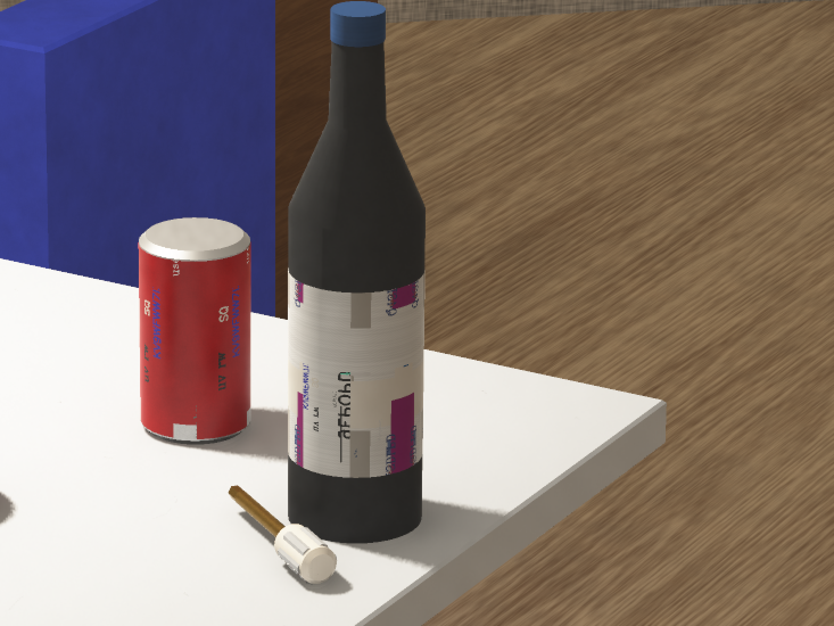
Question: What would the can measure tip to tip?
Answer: ~0.13 meters

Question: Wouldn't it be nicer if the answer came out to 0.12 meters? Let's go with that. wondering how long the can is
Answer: ~0.13 meters

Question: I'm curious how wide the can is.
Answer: ~0.07 meters

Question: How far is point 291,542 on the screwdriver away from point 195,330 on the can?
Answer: ~0.2 meters

